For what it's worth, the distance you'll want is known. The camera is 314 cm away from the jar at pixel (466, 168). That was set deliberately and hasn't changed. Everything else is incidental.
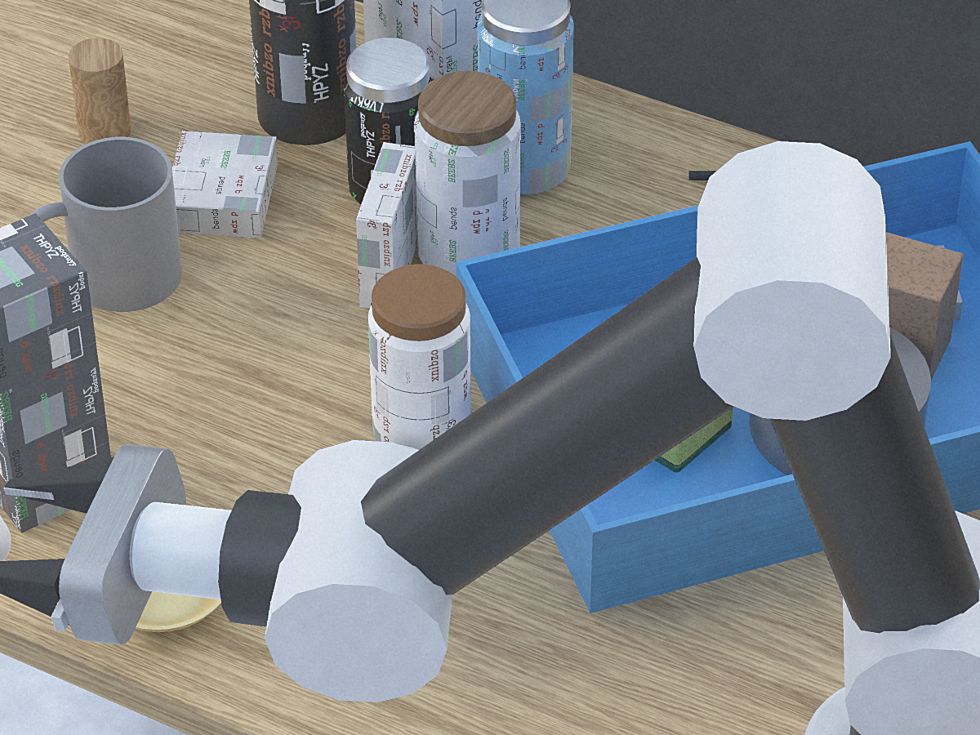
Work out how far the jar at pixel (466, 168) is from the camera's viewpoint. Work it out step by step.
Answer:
Depth ≈ 314.0 cm (your figure)
Answer: 314.0 cm
